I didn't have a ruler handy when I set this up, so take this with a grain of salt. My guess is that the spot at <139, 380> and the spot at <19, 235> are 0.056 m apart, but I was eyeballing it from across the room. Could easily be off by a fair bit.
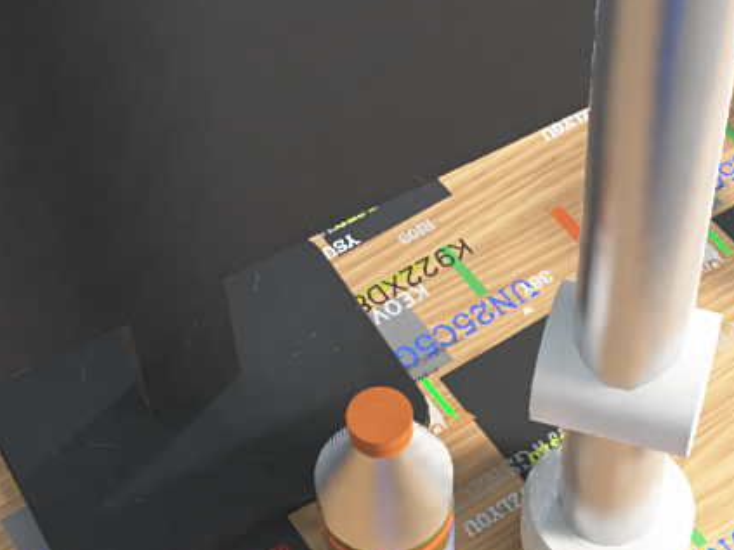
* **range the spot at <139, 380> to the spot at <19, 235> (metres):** 0.187
